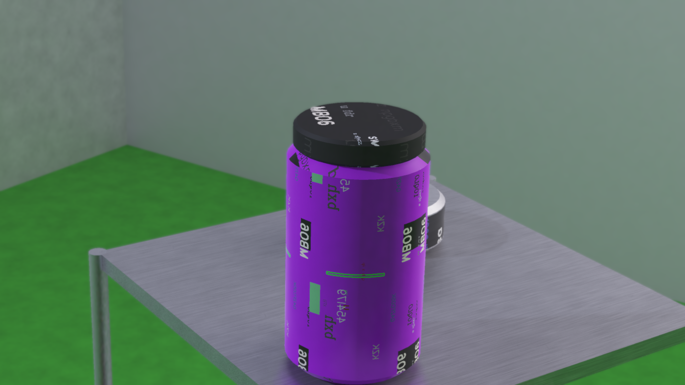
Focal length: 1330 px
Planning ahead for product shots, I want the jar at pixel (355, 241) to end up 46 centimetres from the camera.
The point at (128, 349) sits 334.5 centimetres from the camera.
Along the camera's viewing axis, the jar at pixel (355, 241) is 73.6 centimetres out.
